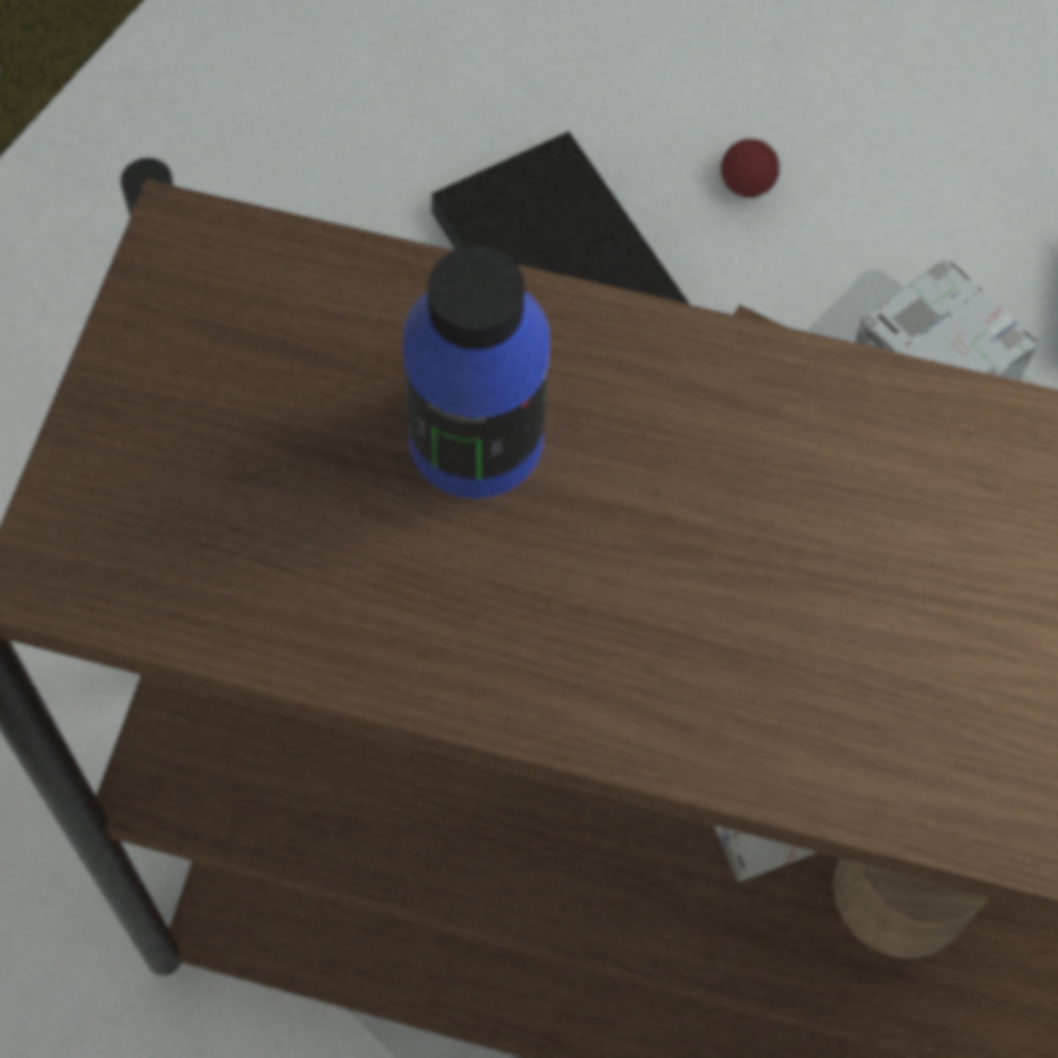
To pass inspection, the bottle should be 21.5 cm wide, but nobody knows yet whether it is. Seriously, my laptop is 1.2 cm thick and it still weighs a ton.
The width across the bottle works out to 4.4 cm.
